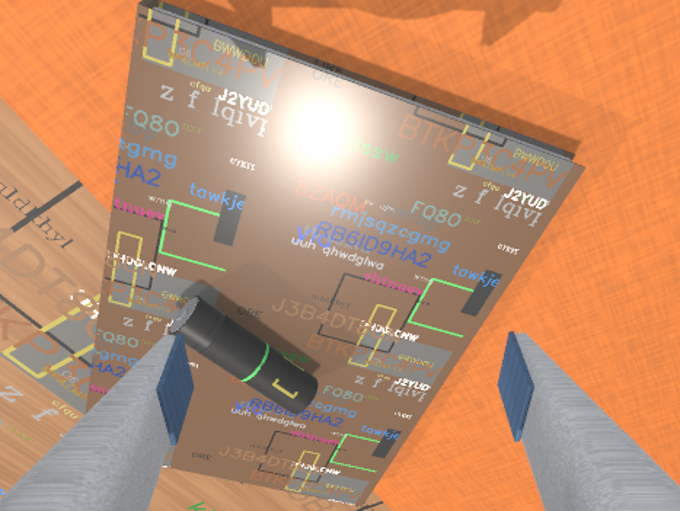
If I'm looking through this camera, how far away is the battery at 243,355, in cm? 22 cm
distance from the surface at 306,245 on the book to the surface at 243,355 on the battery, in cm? 5.2 cm
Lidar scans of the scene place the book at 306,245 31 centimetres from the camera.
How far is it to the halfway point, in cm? 15.5 cm
